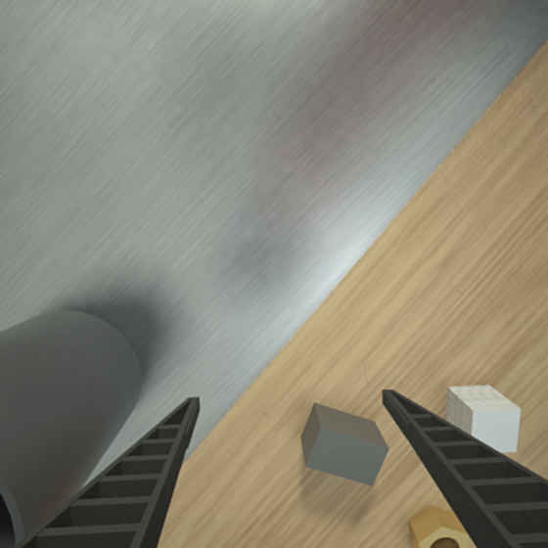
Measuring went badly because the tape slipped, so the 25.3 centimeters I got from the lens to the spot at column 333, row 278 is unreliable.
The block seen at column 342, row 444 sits 19.6 centimeters from the camera.
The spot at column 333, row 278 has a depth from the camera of 20.9 centimeters.
